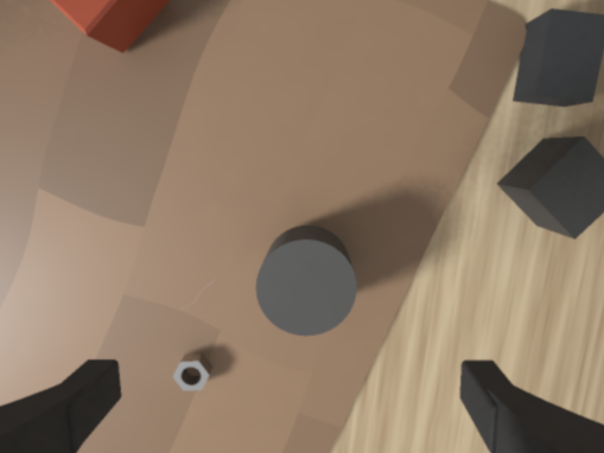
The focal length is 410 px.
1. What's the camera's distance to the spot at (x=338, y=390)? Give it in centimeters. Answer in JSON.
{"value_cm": 22}
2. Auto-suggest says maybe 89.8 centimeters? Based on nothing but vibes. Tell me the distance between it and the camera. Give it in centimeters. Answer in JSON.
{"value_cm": 22}
